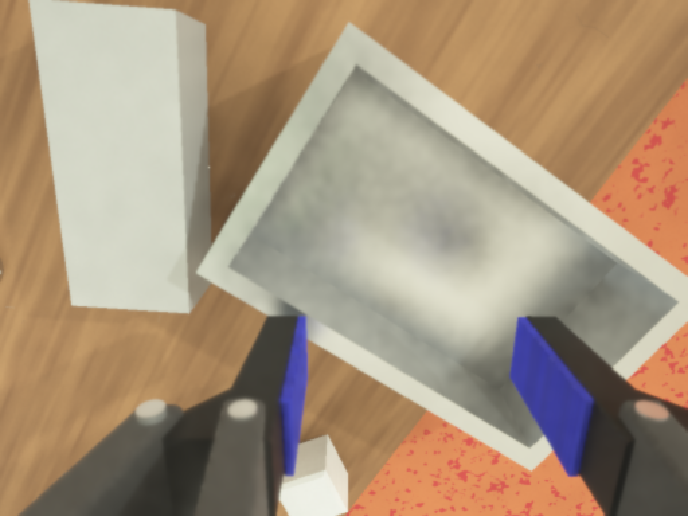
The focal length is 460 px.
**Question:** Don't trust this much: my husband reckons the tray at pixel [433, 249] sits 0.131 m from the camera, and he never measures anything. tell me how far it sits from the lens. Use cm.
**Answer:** Roughly 15 cm

